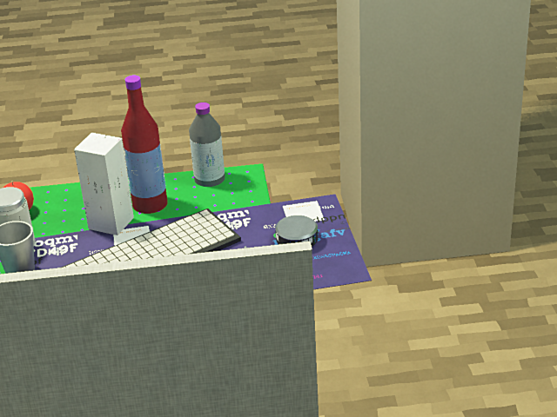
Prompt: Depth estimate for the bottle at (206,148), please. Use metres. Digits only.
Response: 2.36

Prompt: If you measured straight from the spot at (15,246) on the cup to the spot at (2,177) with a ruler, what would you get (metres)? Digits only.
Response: 2

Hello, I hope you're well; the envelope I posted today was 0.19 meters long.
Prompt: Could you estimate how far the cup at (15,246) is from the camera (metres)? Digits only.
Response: 2.11

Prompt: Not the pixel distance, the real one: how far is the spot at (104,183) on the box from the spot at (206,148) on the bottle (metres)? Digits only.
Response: 0.26

